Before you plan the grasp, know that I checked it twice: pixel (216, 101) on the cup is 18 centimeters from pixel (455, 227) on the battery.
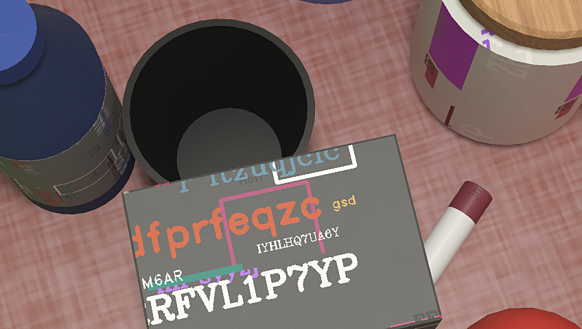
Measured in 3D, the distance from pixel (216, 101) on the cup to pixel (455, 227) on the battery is 18 centimeters.
